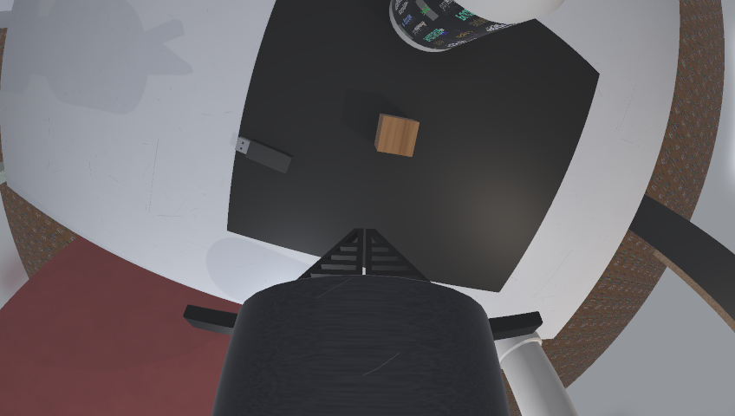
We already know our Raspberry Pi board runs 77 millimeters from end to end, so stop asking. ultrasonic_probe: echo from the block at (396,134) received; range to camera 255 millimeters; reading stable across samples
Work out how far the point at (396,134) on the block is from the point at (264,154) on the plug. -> 148 millimeters
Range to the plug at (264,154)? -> It's 281 millimeters away.
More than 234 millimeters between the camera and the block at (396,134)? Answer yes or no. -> Yes.
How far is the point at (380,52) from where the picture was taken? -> It's 251 millimeters away.
